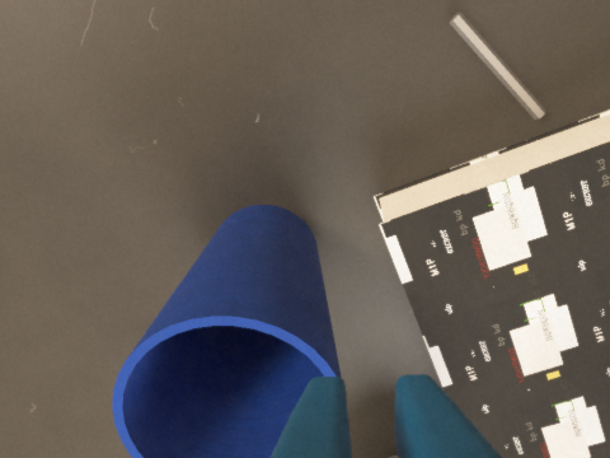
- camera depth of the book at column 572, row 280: 0.248 m
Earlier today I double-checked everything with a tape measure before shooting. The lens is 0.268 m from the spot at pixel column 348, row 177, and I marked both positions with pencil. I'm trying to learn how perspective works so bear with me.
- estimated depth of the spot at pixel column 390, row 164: 0.265 m
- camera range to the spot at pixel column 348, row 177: 0.268 m
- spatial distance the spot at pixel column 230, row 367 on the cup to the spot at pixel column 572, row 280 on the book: 0.142 m
